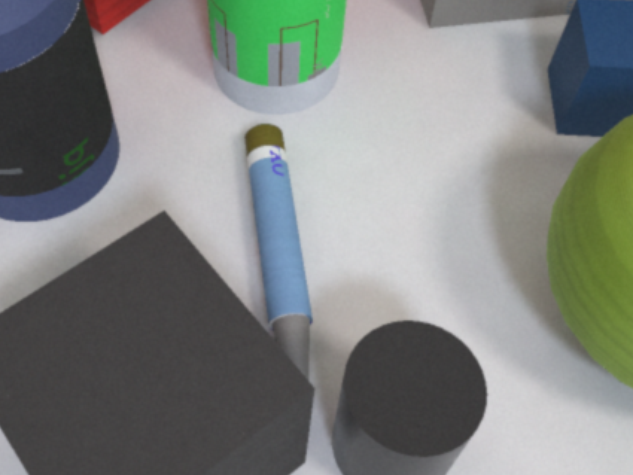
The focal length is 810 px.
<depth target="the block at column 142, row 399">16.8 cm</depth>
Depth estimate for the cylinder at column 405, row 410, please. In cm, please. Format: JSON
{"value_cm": 18.3}
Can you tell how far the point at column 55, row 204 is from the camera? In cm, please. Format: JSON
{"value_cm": 25}
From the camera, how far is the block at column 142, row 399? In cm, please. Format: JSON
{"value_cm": 16.8}
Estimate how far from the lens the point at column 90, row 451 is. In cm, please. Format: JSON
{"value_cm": 16.2}
